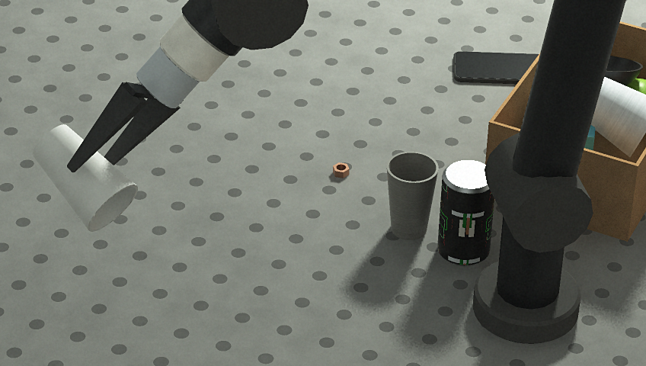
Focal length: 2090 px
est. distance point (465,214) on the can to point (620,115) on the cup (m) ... 0.27
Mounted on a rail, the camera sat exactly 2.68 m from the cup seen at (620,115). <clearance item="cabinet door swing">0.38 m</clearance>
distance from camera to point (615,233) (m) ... 2.66
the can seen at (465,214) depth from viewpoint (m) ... 2.56
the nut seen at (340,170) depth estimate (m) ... 2.75
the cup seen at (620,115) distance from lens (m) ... 2.68
